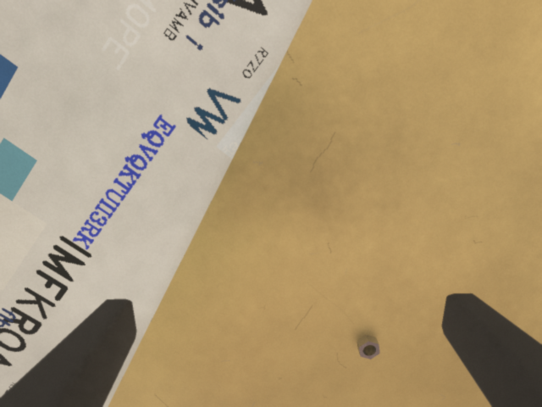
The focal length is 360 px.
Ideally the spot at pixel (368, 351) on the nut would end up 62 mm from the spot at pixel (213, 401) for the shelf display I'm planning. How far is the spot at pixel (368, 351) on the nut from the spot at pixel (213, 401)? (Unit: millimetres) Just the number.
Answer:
86
